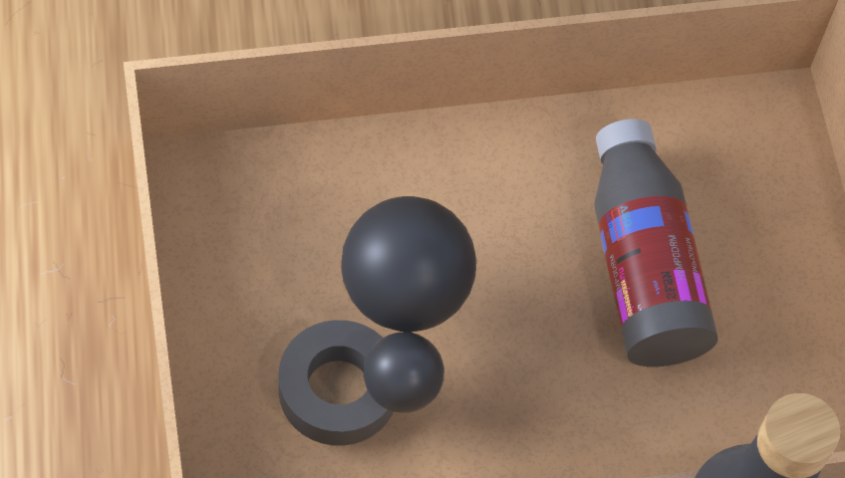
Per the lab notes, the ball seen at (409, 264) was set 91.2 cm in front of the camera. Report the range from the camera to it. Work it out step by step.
Depth = 91.2 cm (as stated)
No estimate is needed, so the answer is 91.2 cm.
